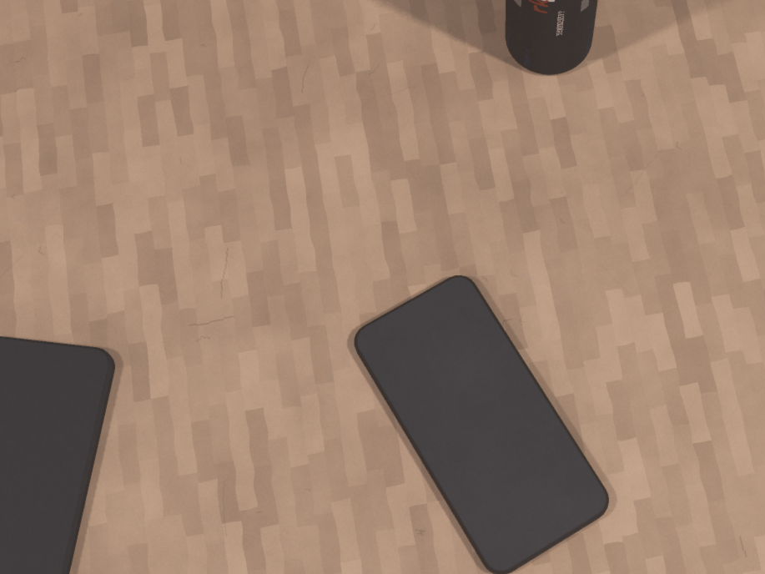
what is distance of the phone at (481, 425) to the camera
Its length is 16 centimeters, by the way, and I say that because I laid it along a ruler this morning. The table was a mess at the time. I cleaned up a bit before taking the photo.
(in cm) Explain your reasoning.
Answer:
True size = 16.0 cm (your figure)
Opposite edges: (408, 300), (555, 544)
Size in pixels = √((555 - 408)² + (544 - 300)²) = 285 px
Focal length ≈ 1300 px
Depth = focal length × true size / size in pixels = 1300 × 16.0 / 285 = 73.0 cm
